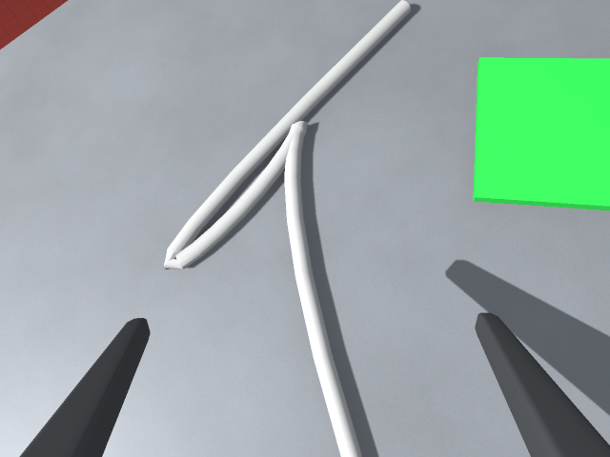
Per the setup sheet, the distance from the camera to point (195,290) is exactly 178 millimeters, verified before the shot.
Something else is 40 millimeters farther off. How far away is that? 218 millimeters
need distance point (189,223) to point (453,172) Around 108 millimeters
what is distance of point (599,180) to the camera Around 162 millimeters
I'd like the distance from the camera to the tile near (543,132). Around 171 millimeters
